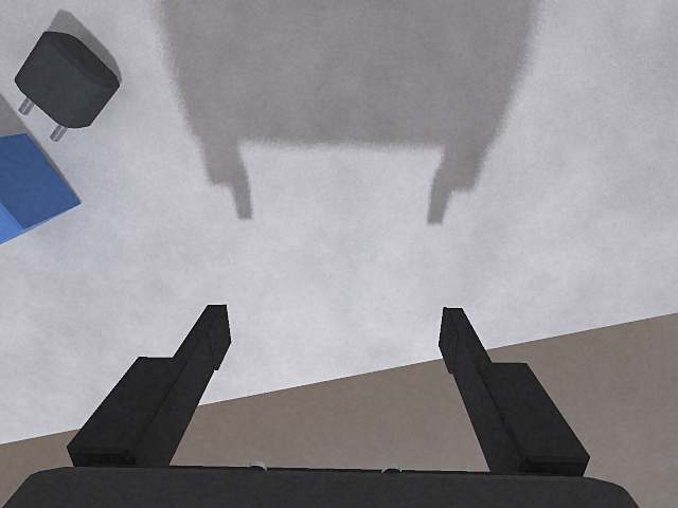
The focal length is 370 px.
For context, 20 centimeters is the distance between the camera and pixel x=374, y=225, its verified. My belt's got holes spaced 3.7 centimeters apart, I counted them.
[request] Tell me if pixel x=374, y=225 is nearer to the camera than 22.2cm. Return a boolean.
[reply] True
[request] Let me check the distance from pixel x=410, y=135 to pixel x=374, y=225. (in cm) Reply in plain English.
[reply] I get 4.9cm.
